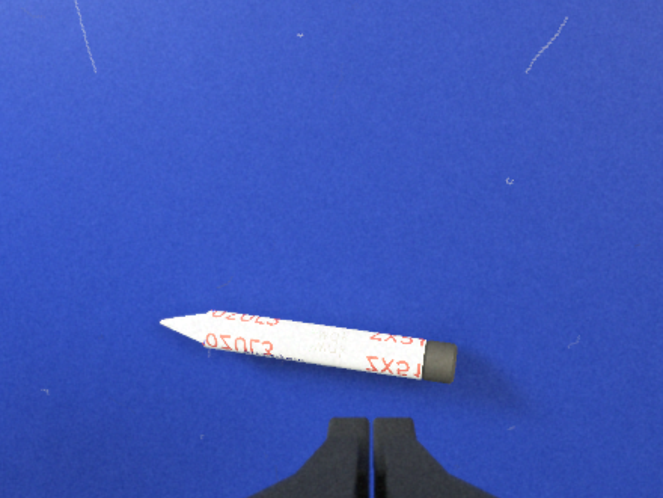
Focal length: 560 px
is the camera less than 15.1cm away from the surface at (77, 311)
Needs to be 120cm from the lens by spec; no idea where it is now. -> No
